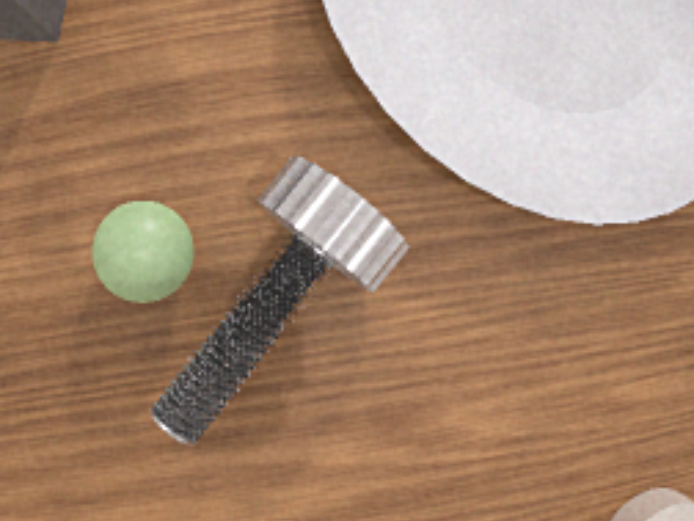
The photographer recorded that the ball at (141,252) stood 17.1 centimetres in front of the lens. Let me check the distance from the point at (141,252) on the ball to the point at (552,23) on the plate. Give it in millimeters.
152
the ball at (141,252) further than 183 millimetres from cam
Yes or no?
No.
